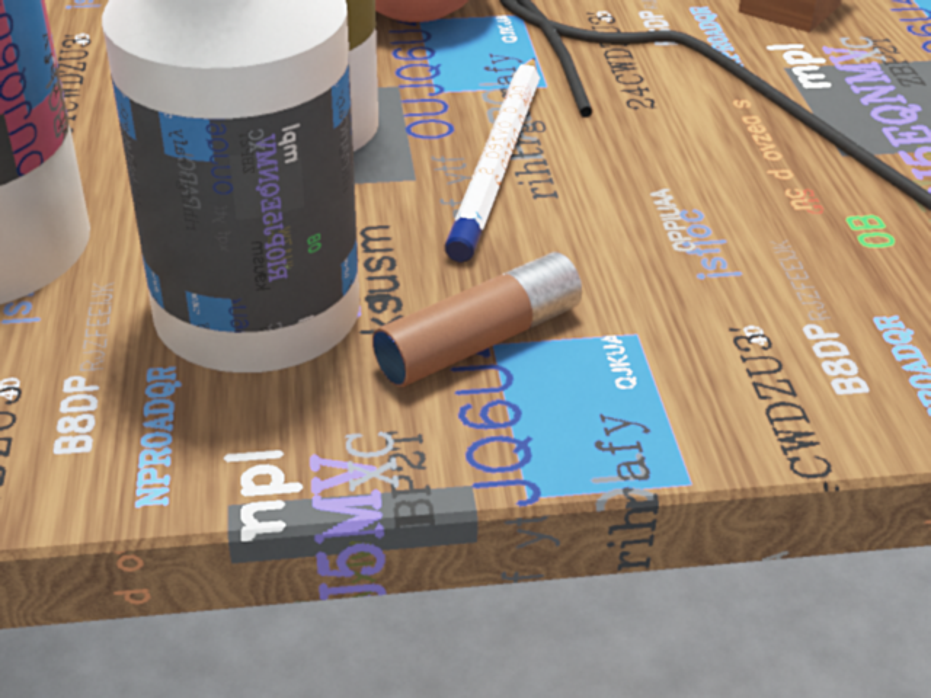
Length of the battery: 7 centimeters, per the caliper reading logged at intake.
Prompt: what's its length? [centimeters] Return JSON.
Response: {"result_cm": 7}

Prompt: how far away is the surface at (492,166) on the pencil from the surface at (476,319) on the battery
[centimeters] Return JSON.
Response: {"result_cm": 10}

